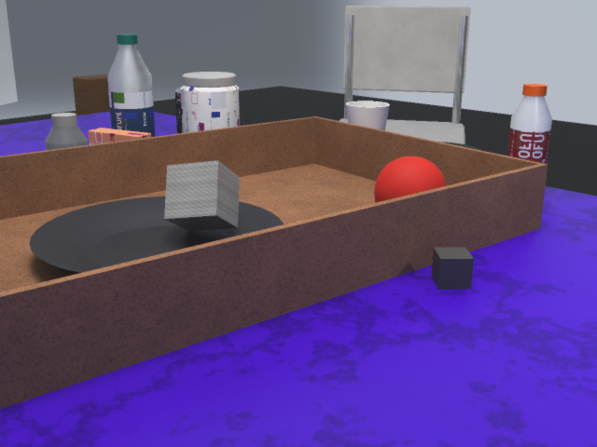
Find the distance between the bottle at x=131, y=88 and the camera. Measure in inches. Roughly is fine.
39 inches
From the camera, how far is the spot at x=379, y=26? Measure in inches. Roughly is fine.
94 inches
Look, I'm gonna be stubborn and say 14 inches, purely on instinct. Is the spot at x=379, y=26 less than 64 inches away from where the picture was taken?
nope
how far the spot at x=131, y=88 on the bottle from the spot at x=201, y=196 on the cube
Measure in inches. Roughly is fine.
15 inches
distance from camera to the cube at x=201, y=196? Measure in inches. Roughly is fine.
27 inches
